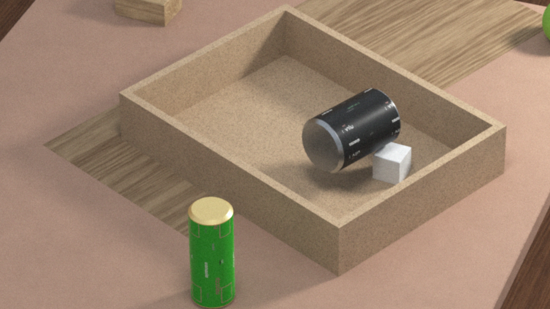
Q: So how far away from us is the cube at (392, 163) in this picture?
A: Around 3.2 m.
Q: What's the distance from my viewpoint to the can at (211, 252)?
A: Around 2.98 m.
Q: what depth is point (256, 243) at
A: Around 3.13 m.
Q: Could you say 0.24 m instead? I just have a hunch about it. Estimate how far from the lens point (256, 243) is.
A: Around 3.13 m.
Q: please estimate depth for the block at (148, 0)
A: Around 3.51 m.
